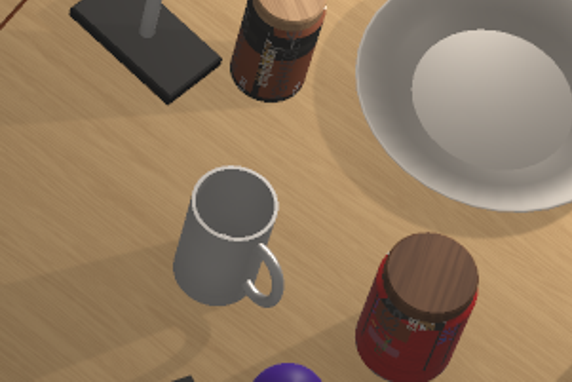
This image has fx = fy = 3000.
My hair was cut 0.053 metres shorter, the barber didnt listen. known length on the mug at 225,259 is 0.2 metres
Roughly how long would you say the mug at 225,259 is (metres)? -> It's 0.2 metres long.
